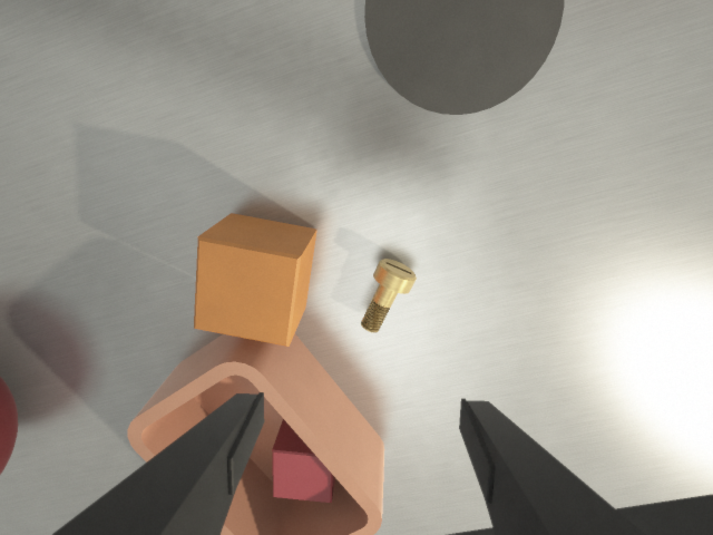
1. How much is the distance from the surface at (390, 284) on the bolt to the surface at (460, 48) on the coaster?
Roughly 122 millimetres.
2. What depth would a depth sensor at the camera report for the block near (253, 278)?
Roughly 224 millimetres.
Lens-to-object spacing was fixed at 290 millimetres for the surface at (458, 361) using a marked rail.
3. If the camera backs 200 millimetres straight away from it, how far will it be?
490 millimetres.
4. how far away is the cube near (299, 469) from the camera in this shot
Roughly 279 millimetres.
